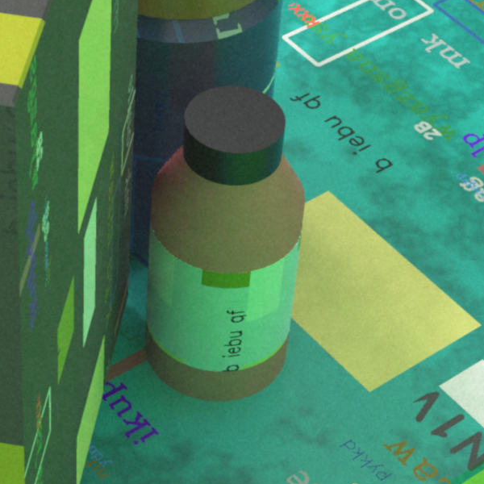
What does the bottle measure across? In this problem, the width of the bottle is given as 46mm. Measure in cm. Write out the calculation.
True span ≈ 4.6 cm, as given
No estimate is needed, so the answer is 4.6 cm.
